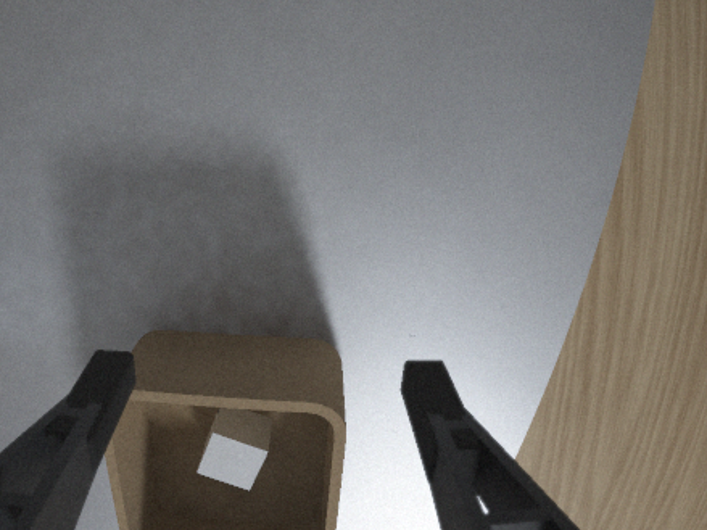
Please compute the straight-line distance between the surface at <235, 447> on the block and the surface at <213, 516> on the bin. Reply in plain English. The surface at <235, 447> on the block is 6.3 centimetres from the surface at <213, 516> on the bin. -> That's given as 6.3 centimetres.
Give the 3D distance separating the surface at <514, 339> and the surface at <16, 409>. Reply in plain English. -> Straight line: 20.8 centimetres.
